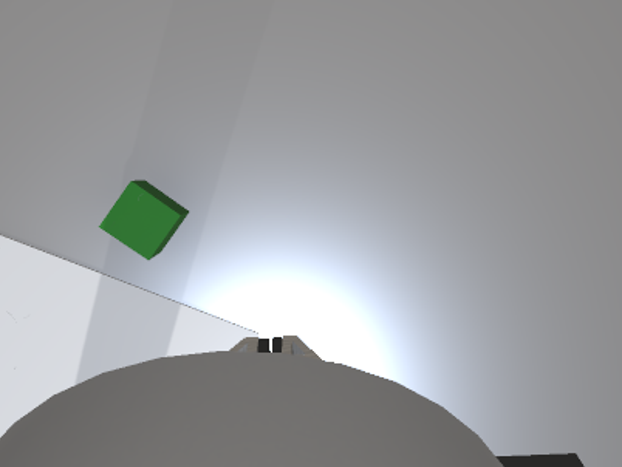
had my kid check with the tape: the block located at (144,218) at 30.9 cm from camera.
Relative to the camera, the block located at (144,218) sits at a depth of 30.9 cm.
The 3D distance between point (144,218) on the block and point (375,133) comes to 16.4 cm.
